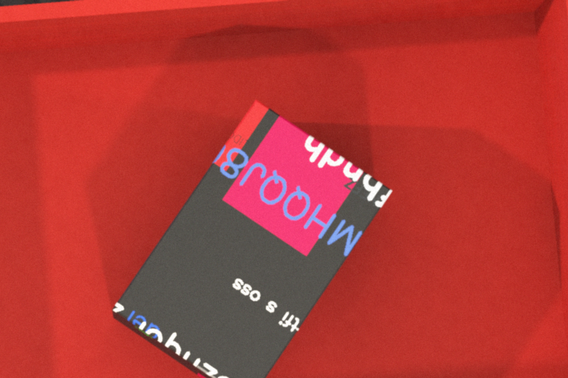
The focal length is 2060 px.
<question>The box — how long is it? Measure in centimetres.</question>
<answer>12.1 cm</answer>
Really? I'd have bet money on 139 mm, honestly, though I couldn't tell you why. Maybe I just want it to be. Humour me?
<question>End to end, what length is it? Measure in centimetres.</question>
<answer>12.1 cm</answer>
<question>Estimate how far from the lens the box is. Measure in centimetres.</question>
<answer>94.8 cm</answer>
